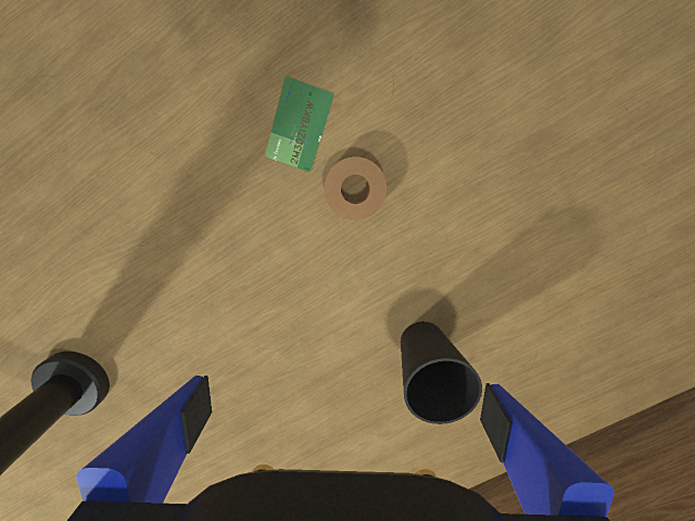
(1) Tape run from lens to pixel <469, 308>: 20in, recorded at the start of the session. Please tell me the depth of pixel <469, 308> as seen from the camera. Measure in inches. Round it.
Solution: 20in
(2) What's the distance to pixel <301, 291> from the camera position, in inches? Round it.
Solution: approx. 20in
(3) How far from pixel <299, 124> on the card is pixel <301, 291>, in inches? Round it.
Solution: approx. 9in
